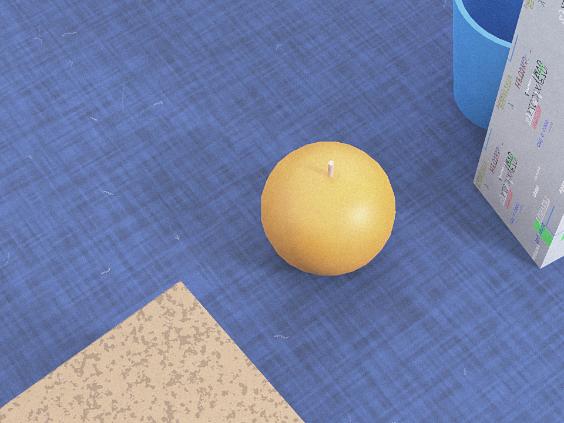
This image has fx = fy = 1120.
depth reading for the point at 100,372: 426 mm
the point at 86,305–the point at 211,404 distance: 134 mm
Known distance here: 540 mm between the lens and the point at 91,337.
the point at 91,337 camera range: 540 mm
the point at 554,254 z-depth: 552 mm
